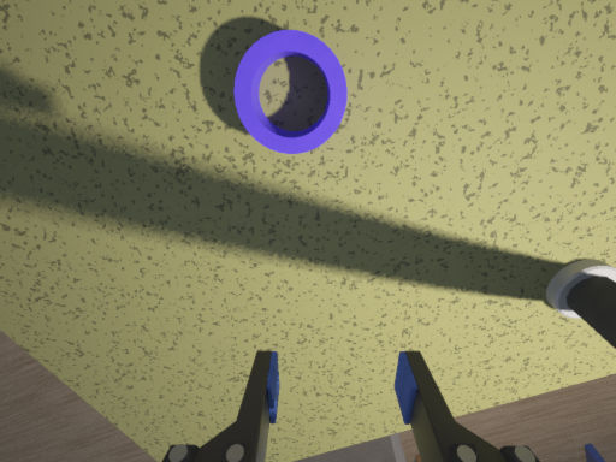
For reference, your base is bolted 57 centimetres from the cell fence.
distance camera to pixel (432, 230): 40 centimetres
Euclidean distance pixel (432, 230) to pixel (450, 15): 24 centimetres
